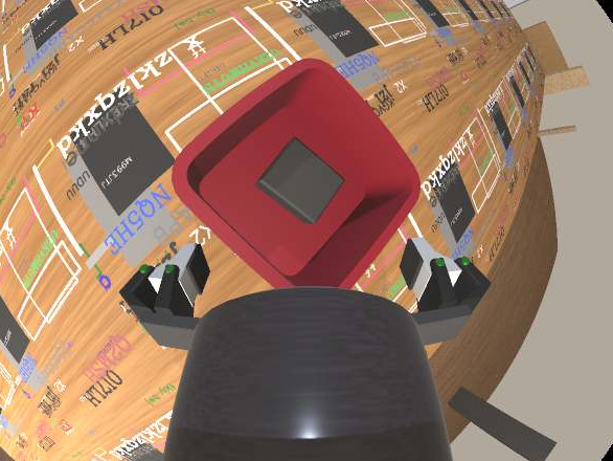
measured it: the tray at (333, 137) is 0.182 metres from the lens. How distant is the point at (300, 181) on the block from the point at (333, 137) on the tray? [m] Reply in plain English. Straight-line distance, the point at (333, 137) on the tray to the point at (300, 181) on the block: 0.055 metres.
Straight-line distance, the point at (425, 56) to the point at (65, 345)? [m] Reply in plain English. Measured point to point, the point at (425, 56) and the point at (65, 345) are 0.544 metres apart.
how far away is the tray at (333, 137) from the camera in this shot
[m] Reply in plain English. The tray at (333, 137) is at a depth of 0.182 metres.
